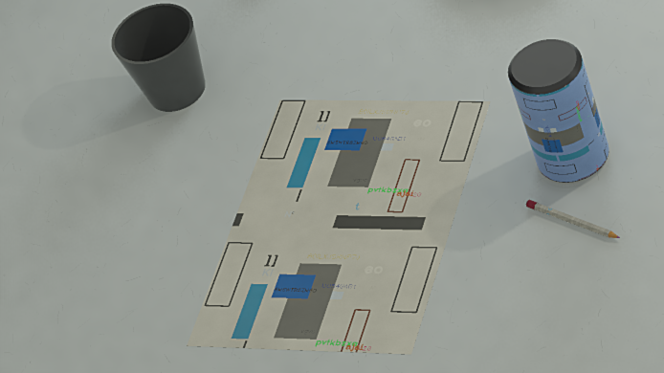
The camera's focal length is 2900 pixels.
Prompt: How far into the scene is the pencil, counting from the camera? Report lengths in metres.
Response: 2.53 m.

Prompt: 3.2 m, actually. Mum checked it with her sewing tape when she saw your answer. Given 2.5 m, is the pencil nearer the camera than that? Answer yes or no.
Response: No.

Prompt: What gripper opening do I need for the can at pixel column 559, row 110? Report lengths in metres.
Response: 0.08 m.

